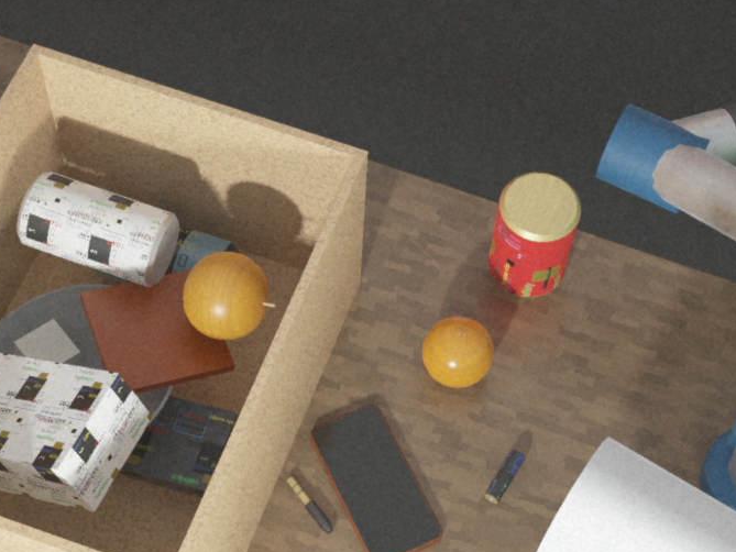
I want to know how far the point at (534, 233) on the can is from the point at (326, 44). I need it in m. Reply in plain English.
Just about 1.3 m.
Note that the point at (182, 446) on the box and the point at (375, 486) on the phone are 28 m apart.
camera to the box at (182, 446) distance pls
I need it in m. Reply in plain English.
The camera is 1.38 m from the box at (182, 446).
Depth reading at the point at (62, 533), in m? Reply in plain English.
I'd say 1.38 m.
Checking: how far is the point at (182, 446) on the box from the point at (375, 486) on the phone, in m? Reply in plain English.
I think there's been a mix-up: it looks like 0.17 m, not 28 m.
